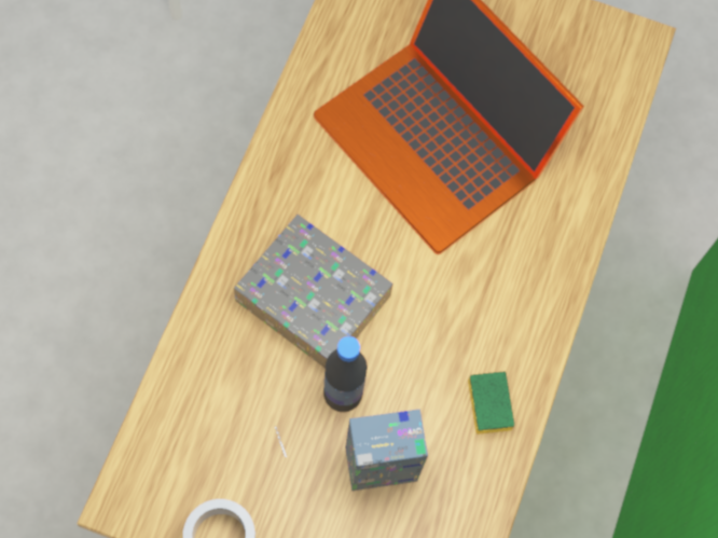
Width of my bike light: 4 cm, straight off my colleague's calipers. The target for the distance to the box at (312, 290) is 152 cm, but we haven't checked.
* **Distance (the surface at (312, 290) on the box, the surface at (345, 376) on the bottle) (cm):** 20
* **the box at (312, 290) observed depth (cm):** 199
